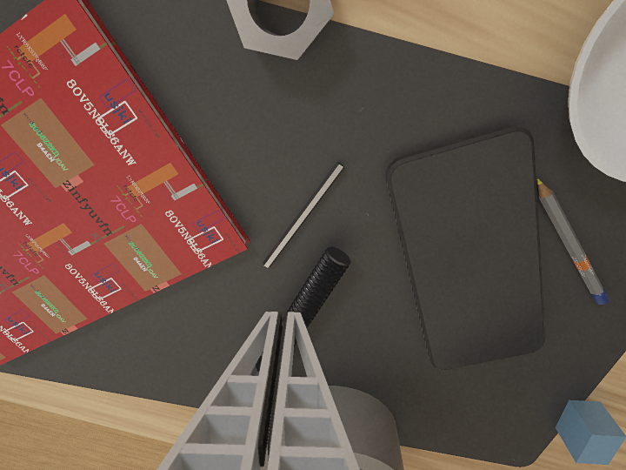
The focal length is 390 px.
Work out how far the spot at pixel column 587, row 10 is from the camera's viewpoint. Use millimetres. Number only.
168
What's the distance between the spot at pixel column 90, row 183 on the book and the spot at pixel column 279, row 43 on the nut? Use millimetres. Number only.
121
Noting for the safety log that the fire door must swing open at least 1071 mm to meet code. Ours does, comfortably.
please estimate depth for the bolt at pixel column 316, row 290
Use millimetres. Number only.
214
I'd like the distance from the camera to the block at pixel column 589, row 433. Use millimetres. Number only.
253
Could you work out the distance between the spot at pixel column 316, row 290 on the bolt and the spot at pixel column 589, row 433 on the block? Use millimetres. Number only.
208
